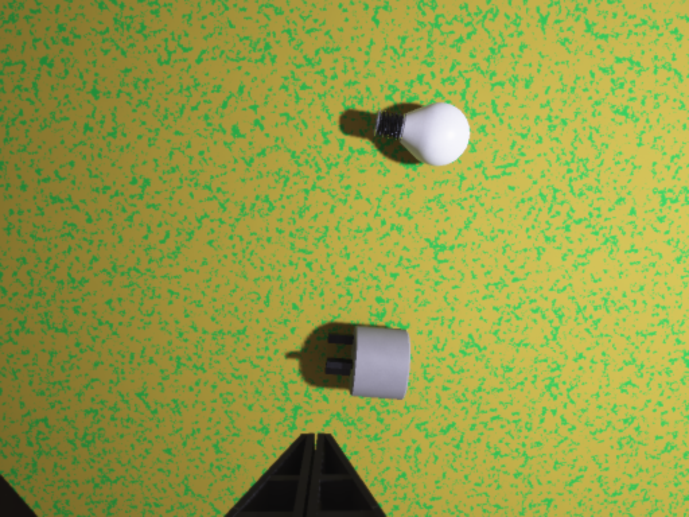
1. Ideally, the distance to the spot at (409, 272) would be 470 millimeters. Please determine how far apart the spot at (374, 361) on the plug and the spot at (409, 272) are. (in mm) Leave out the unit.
69
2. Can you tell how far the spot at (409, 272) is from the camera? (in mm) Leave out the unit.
343
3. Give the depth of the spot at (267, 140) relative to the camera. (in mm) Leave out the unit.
328
